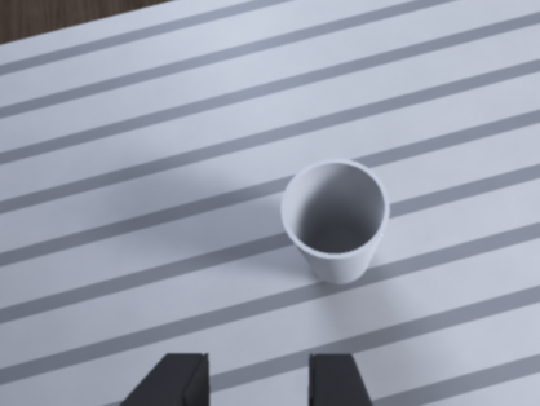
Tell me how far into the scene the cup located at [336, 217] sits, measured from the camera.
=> about 16.5 in
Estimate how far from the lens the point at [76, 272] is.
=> about 17.9 in
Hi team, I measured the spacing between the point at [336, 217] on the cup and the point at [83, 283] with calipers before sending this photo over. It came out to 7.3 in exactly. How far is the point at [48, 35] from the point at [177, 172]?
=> about 7.1 in
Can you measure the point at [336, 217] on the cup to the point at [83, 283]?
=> 7.3 in
